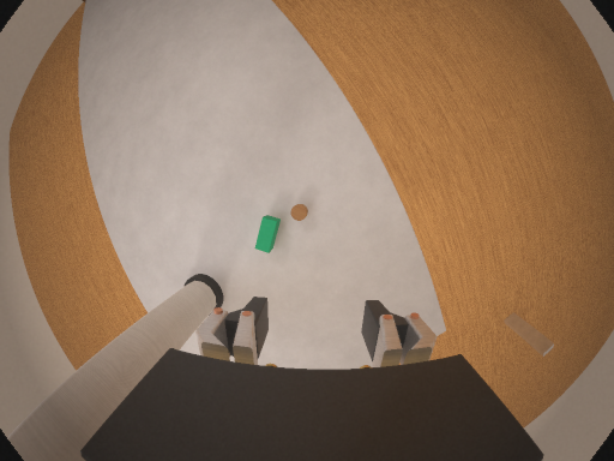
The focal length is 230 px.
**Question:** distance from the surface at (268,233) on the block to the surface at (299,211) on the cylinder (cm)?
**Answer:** 6.2

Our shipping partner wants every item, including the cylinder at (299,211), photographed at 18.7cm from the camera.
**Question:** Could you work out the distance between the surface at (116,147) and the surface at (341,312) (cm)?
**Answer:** 65.3

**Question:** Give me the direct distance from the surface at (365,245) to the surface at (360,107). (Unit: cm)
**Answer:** 86.6

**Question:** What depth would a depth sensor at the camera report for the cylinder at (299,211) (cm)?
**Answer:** 36.7

